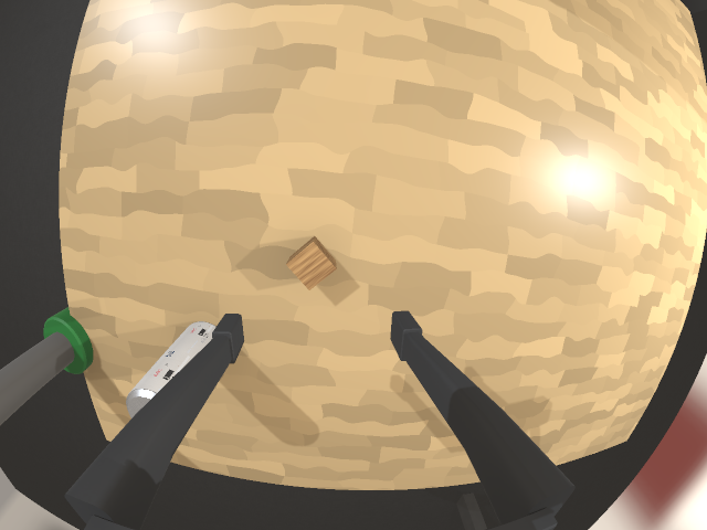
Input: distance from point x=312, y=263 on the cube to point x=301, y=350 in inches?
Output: 4.3 inches.
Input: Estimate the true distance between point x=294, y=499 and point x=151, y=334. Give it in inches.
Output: 78 inches.
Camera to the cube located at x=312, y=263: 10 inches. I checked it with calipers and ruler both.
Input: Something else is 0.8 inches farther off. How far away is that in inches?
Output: 10.8 inches.
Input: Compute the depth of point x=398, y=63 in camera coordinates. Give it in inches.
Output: 9.6 inches.
